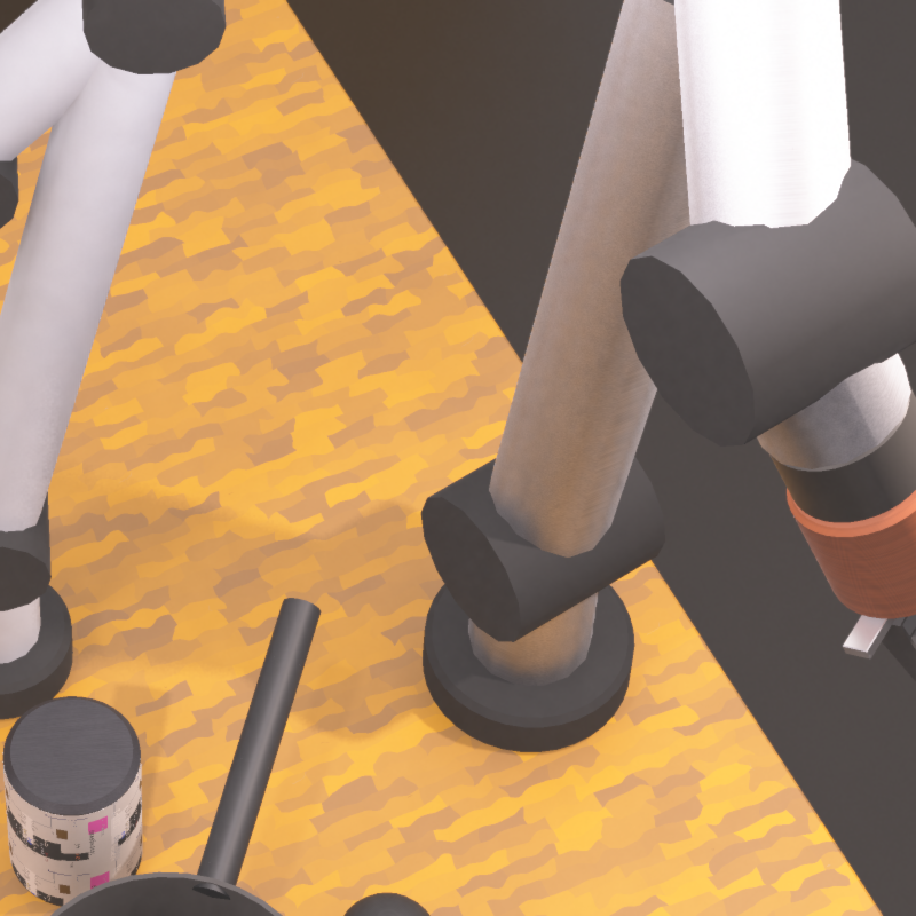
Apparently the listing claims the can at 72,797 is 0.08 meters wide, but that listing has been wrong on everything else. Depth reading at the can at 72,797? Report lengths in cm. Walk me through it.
True size ~ 7.3 cm
Edge pixels: (5, 805), (141, 796)
Size in pixels = sqrt((141 - 5)**2 + (805 - 796)**2) = 136 px
Focal length ~ 4310 px
Distance from the camera = focal length * true size / size in pixels = 4310 * 7.3 / 136 = 231.3 cm
